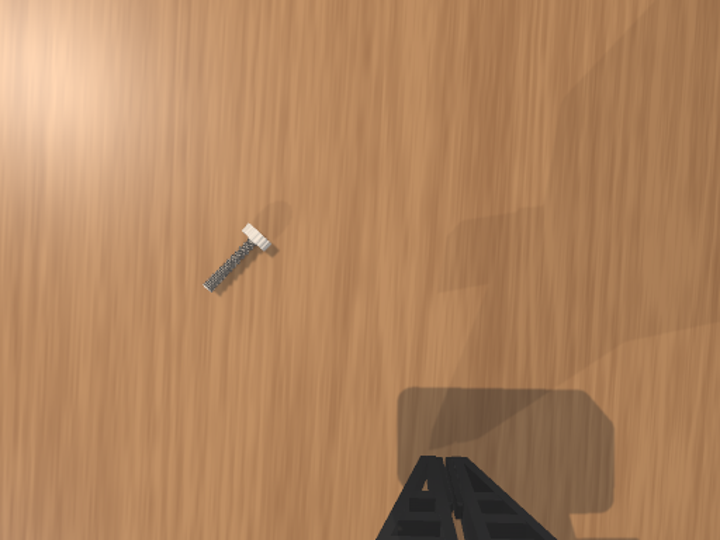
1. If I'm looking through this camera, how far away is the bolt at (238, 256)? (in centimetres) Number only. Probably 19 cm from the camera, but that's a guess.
11.5
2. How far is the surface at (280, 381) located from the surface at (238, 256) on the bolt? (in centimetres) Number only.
3.3
